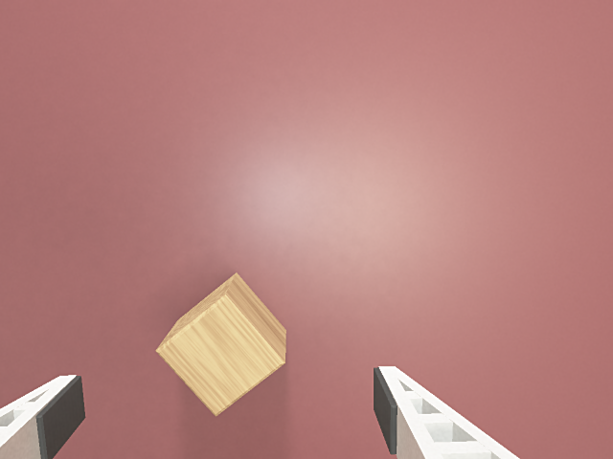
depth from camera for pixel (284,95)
0.194 m

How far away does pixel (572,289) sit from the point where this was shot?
0.214 m

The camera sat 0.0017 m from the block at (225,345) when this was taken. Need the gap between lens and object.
It looks closer to 0.171 m, so I'd double-check that 0.0017 m.

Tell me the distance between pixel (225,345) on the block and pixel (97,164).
0.106 m

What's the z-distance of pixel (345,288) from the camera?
0.209 m

